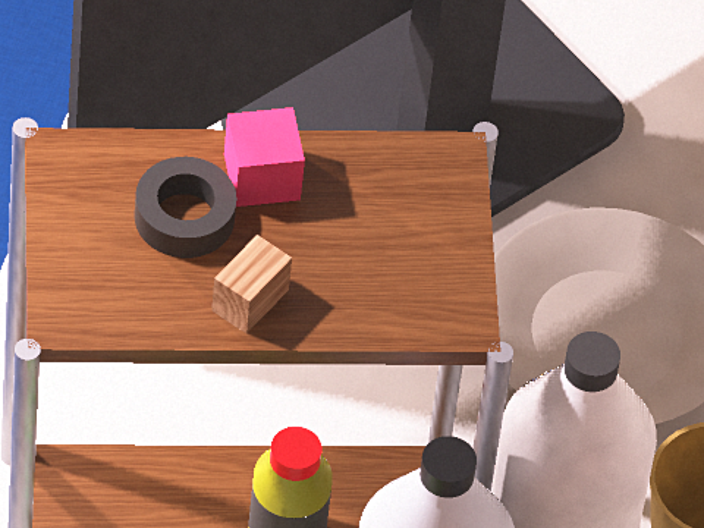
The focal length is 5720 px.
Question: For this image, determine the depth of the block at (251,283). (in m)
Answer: 3.11 m

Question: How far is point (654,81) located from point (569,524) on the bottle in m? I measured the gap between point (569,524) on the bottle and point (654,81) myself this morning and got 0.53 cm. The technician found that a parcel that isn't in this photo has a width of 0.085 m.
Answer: About 0.53 m, going by the photo. Is 0.53 cm a typo?

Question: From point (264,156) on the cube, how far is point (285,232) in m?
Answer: 0.05 m

